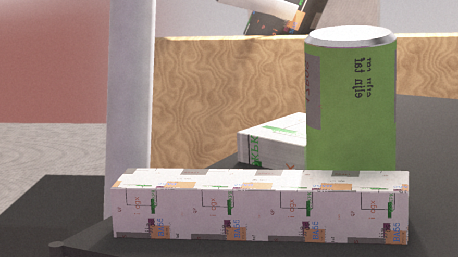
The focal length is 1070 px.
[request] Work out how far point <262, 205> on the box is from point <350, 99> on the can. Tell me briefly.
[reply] 10.7 cm
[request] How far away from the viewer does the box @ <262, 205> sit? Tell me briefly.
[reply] Looks like 71.5 cm.
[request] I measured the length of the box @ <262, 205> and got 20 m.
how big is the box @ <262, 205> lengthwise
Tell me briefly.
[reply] That 20 m doesn't fit this picture. I'd estimate 20 cm.
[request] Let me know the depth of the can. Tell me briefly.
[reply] Somewhere near 75.4 cm.
